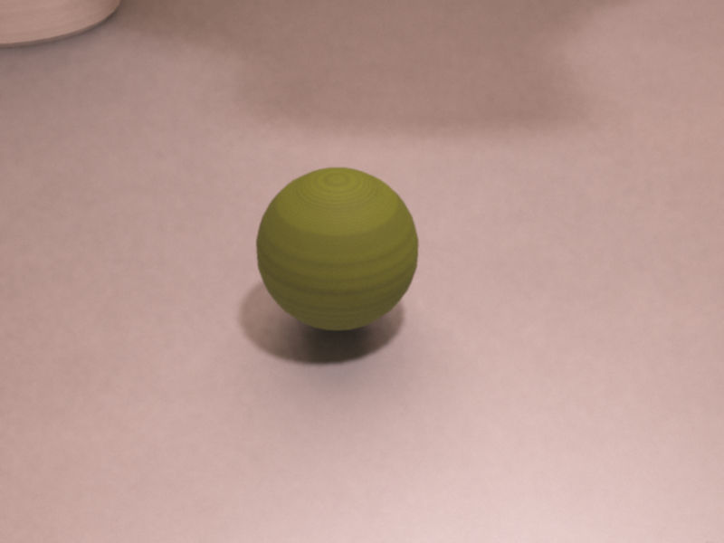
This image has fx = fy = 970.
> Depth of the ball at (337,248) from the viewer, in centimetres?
31.2
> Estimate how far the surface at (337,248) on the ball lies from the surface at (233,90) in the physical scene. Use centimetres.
22.6
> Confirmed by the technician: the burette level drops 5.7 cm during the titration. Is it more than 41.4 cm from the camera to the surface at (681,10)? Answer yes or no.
yes
